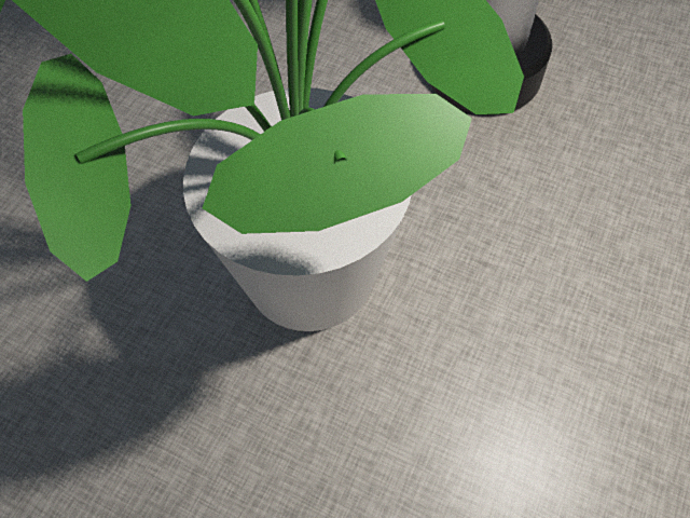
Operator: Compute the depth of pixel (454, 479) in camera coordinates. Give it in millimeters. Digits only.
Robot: 341
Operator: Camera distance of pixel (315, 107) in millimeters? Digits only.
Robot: 336
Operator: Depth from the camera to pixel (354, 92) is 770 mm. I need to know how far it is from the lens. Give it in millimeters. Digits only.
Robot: 770
